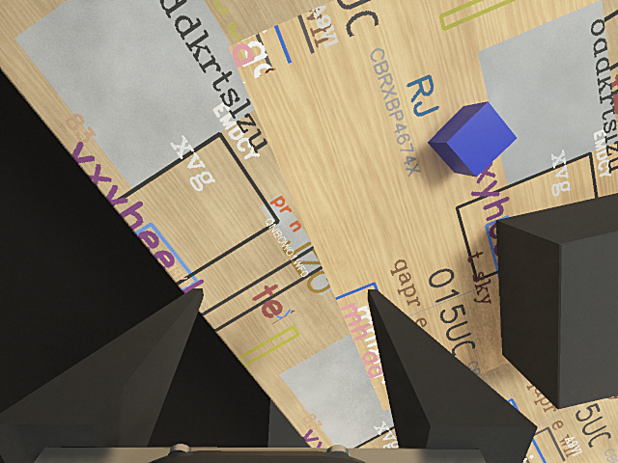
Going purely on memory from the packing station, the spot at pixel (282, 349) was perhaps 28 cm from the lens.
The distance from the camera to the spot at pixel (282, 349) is 25.3 cm.
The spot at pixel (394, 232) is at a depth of 23.4 cm.
